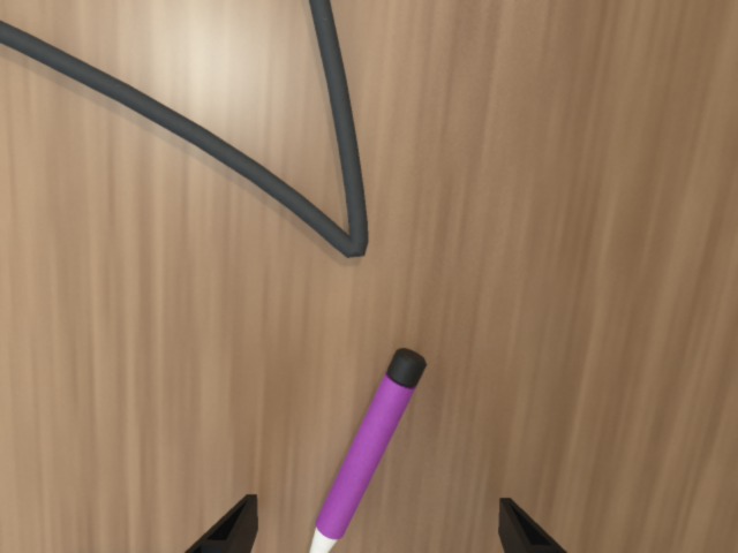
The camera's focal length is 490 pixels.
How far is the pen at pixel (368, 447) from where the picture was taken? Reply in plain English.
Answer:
About 152 mm.
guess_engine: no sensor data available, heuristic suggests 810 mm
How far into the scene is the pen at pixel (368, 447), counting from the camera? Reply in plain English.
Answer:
About 152 mm.
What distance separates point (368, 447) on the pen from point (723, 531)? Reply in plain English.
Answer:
I'd say 128 mm.
